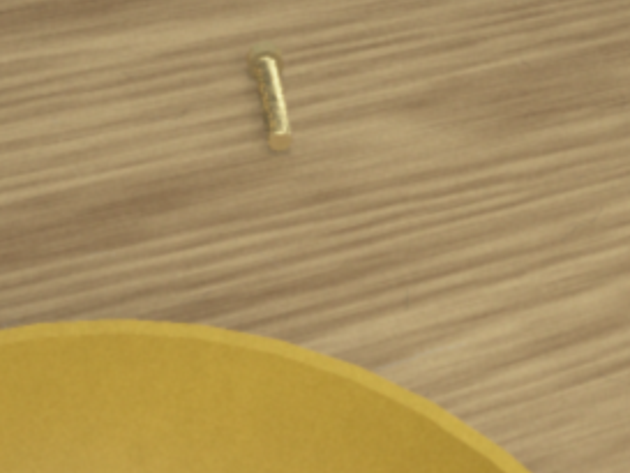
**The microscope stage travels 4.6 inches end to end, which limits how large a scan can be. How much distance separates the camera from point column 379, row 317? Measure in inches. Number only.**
10.4

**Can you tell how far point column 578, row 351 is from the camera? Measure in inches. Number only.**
10.4

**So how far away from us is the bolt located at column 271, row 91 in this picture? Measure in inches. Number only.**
12.2

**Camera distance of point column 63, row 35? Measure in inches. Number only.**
13.1

